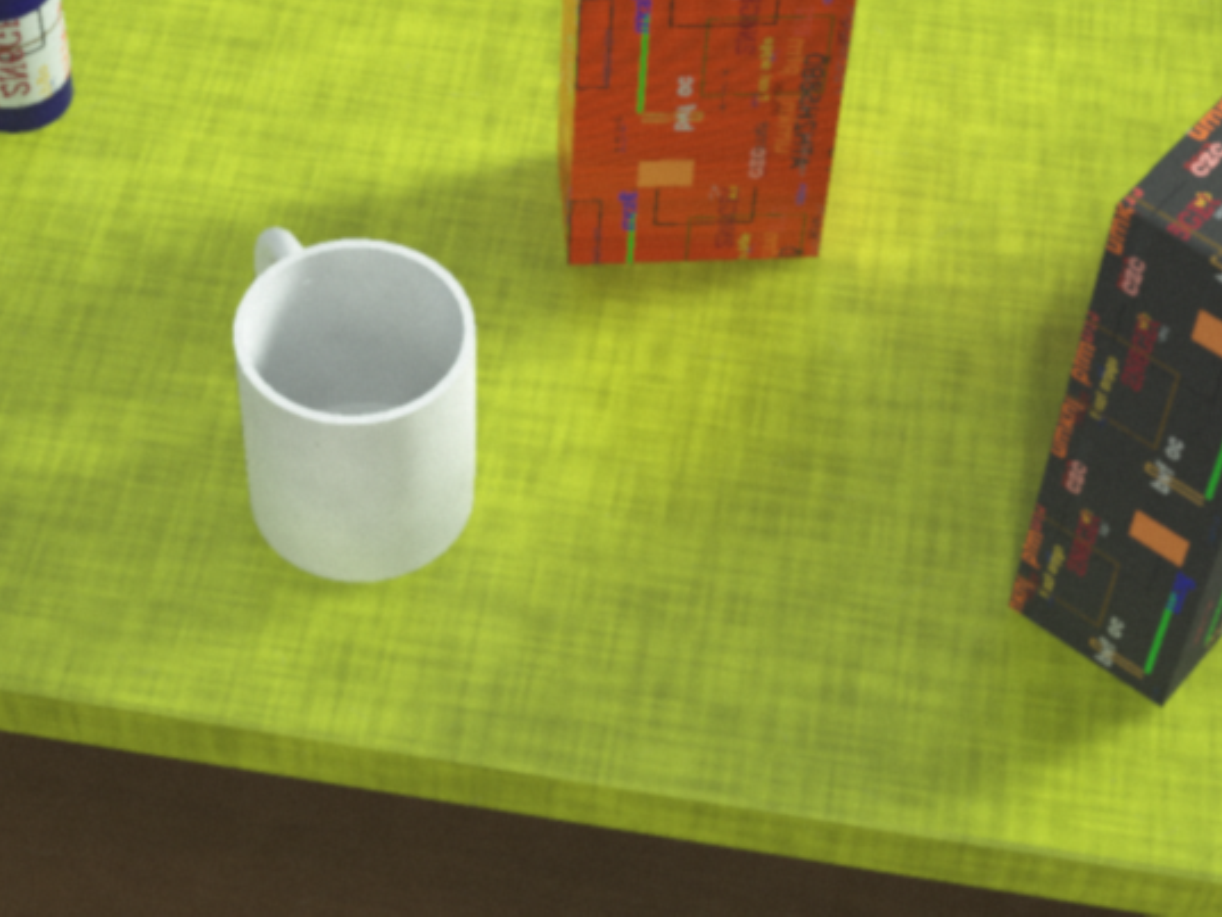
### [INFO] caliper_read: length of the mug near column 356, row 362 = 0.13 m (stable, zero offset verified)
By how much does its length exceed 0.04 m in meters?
0.09 m

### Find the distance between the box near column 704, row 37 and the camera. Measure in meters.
1.068 m

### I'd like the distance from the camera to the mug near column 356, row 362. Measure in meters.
1.092 m

